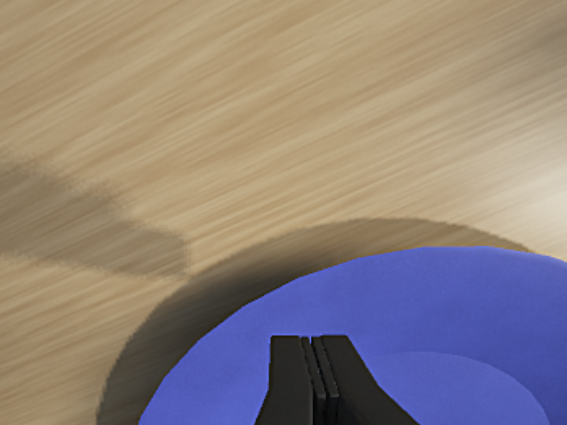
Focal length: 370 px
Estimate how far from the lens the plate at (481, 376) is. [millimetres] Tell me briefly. Looks like 171 mm.
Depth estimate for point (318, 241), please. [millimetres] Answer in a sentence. It's about 149 mm away.
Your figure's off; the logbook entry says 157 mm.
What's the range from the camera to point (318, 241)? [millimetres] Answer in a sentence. No need to estimate: it's 157 mm.
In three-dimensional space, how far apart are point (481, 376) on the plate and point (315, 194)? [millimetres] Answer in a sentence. I get 118 mm.
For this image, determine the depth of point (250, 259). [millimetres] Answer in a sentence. The depth is 156 mm.
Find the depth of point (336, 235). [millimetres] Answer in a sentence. That's 157 mm.
